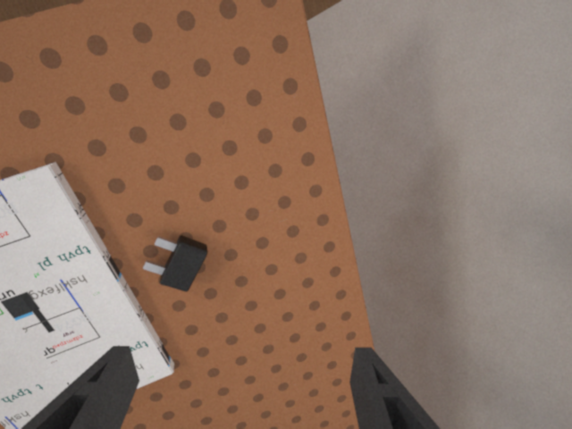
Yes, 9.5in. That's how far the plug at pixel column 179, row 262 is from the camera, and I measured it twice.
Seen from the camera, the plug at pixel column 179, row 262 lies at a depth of 9.5in.
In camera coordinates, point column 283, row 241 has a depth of 11.1in.
